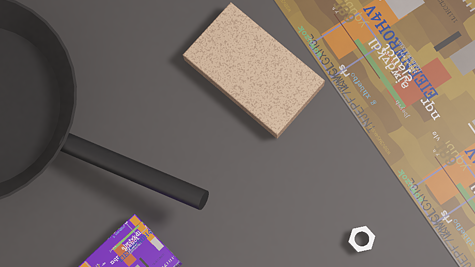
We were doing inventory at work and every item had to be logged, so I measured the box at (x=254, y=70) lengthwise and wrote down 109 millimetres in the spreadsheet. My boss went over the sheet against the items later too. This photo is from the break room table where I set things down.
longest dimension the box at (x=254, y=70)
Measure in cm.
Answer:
10.9 centimeters
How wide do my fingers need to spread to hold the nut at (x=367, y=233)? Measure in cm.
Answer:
2 centimeters
